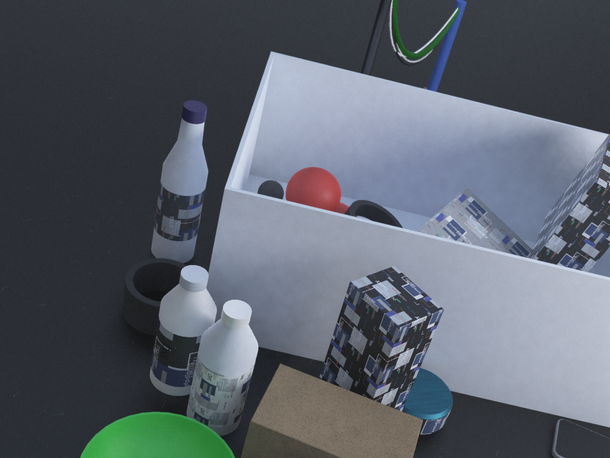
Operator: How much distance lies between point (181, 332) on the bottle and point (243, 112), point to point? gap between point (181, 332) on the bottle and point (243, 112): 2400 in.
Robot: Roughly 28.6 in. The 2400 in figure must have the wrong number or unit.
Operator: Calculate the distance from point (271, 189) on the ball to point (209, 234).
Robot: 4.5 in
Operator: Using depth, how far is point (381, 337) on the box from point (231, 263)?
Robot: 8.5 in
